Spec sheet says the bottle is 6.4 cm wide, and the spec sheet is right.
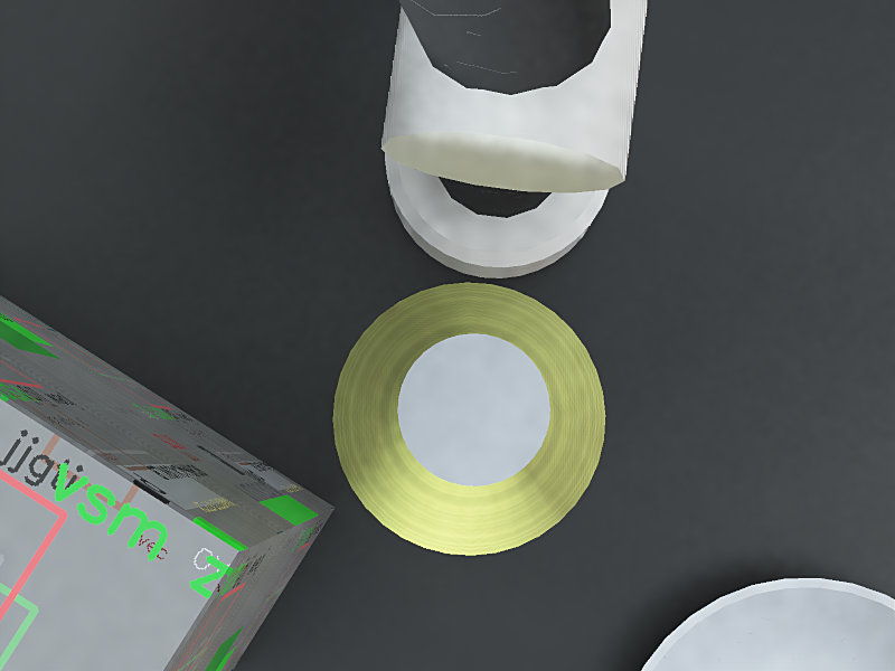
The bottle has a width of 6.4 cm.
